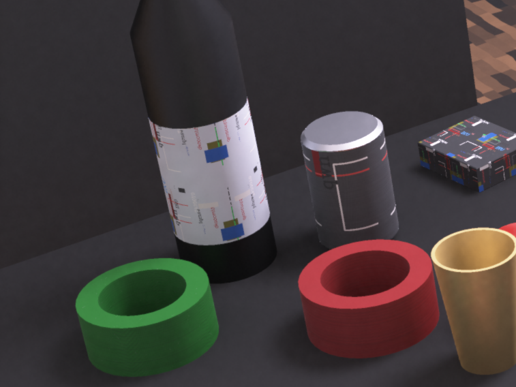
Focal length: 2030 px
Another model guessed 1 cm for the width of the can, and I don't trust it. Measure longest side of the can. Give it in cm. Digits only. 12
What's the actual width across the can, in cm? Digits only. 7
